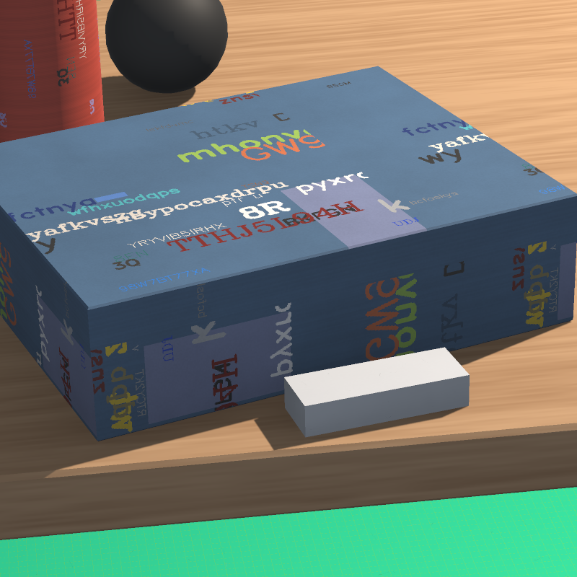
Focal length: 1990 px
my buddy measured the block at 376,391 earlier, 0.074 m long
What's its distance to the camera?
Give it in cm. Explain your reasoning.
True size = 7.4 cm (given)
Edges: (286, 408), (469, 374)
Size in pixels = √((469 − 286)² + (408 − 374)²) = 186 px
Distance from the camera = focal length × true size ÷ size in pixels = 1990 × 7.4 ÷ 186 = 79.2 cm
